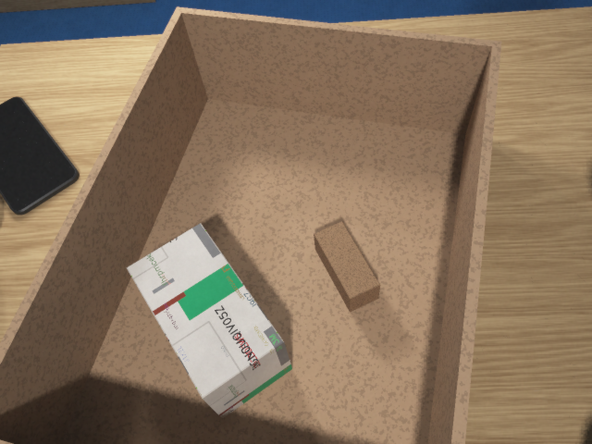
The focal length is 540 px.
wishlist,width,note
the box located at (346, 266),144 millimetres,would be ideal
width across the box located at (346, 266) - 34 millimetres
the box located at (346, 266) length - 73 millimetres
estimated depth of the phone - 583 millimetres
